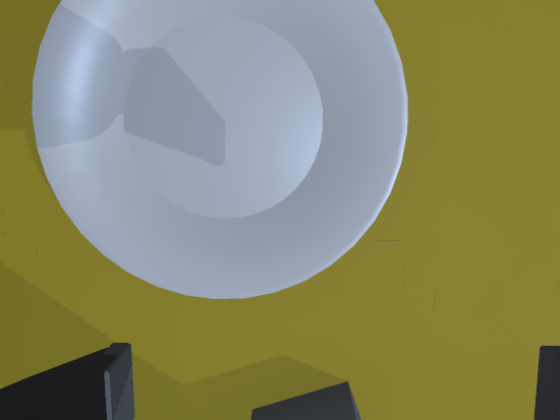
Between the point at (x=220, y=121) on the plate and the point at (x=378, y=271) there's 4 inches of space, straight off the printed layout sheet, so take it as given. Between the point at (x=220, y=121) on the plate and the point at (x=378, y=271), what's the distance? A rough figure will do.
4 inches
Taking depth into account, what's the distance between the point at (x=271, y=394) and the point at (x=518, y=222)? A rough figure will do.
~6 inches
